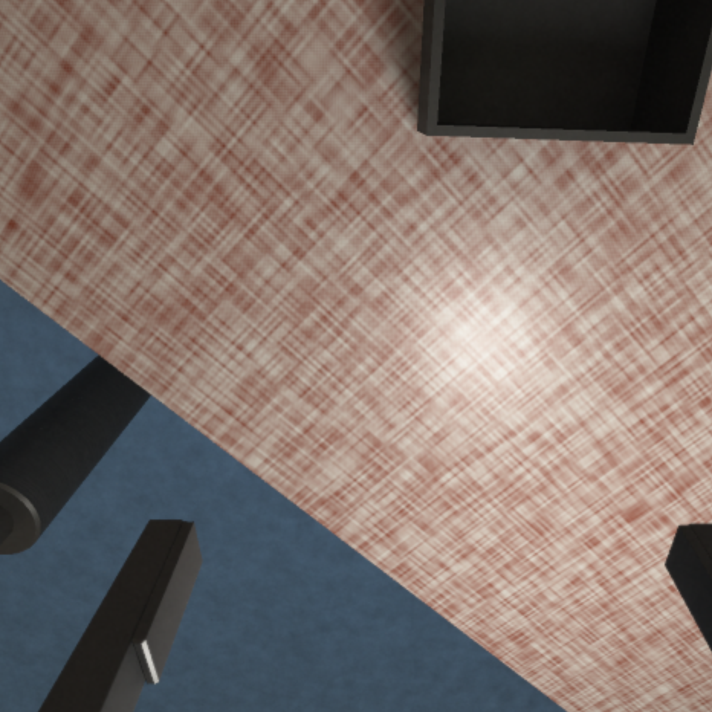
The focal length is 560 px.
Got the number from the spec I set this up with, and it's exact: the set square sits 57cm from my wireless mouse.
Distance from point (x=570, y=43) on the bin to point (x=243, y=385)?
In the real scene, point (x=570, y=43) on the bin and point (x=243, y=385) are separated by 35.6cm, point to point.
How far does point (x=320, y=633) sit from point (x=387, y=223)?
From point (x=387, y=223) to point (x=320, y=633) it is 178.7cm.
